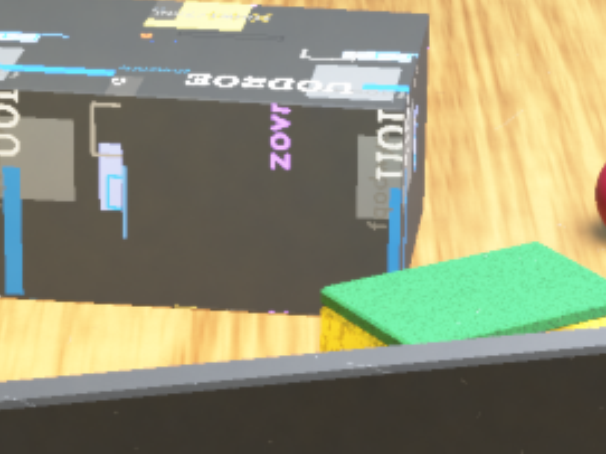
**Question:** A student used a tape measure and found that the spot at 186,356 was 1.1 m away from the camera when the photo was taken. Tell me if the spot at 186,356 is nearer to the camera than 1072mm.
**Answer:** No

